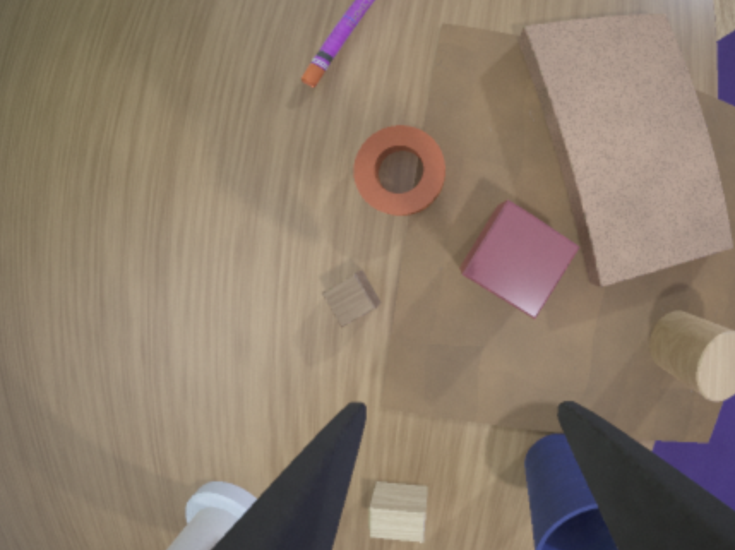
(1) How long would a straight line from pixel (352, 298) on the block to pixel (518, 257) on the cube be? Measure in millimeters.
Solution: 109 mm
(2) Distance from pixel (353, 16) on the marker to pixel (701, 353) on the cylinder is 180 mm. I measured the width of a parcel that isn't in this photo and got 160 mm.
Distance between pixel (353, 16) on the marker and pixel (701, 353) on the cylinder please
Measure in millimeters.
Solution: 180 mm
